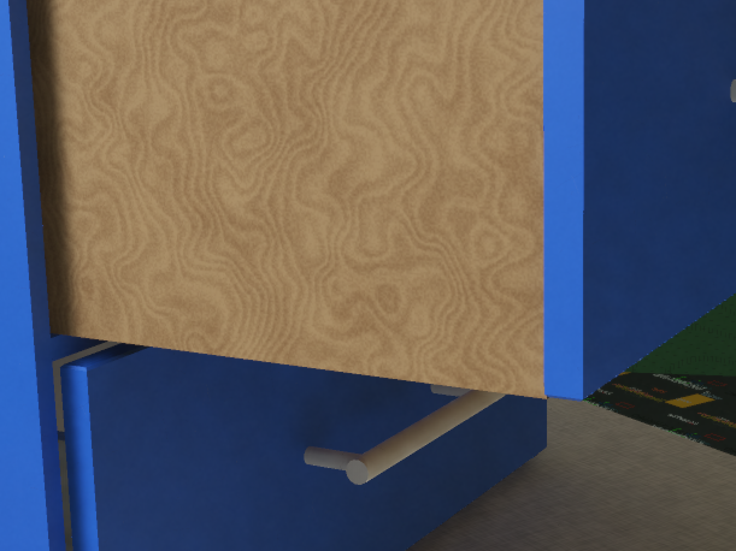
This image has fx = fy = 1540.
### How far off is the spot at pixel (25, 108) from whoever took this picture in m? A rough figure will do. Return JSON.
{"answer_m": 0.51}

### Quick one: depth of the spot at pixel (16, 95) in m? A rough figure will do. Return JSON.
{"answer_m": 0.51}

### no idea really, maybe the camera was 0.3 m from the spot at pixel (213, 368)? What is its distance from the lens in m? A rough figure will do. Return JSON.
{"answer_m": 0.6}

